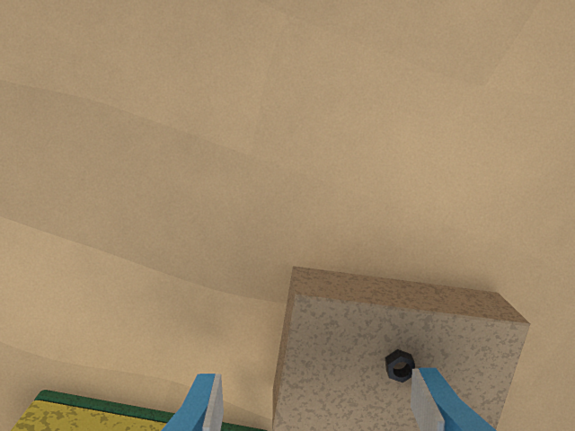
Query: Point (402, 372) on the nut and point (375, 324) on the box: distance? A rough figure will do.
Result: approx 0.02 m
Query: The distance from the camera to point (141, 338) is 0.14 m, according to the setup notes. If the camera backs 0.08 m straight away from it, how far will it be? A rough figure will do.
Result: Going by the figure you gave, it's 0.22 m.
